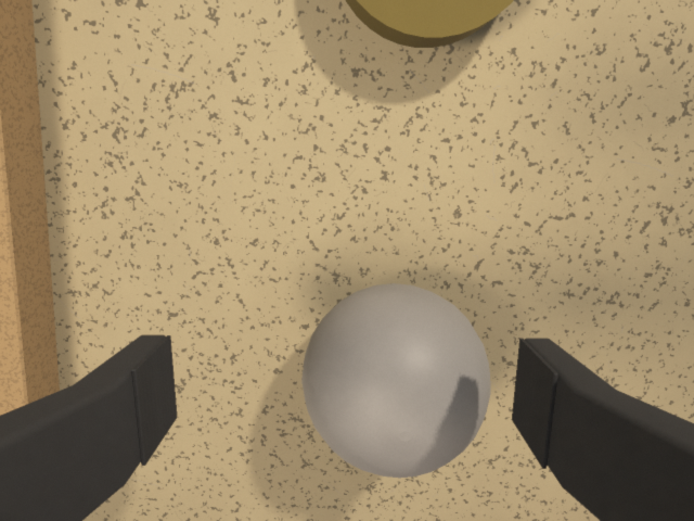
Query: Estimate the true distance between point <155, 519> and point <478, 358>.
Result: Close to 18.8 centimetres.
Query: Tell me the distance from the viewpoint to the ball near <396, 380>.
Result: Maybe 12.9 centimetres.
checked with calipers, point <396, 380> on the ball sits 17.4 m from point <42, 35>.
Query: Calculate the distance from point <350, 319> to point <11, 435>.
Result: About 9.1 centimetres apart.
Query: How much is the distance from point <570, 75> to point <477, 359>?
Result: 11 centimetres
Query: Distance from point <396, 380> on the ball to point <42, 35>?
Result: I think there's been a mix-up: it looks like 17.4 centimetres, not 17.4 m.
